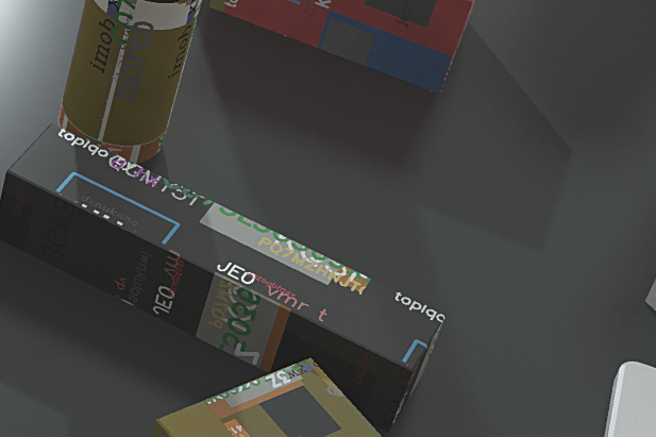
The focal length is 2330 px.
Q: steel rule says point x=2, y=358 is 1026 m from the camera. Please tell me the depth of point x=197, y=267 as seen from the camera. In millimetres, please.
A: ~1041 millimetres
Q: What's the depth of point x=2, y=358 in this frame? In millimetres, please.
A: It looks closer to 1026 millimetres, so I'd double-check that 1026 m.
